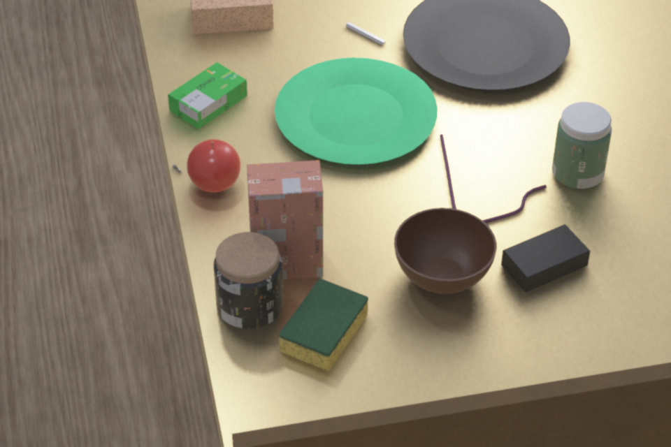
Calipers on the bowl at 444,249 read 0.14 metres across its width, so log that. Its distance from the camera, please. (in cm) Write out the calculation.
Actual size = 14.0 cm (your figure)
Endpoints: (395, 250), (495, 250)
Apparent size = 495 − 395 = 100 px
Focal length ≈ 1580 px
Depth = focal length × actual size ÷ apparent size = 1580 × 14.0 ÷ 100 = 221.2 cm
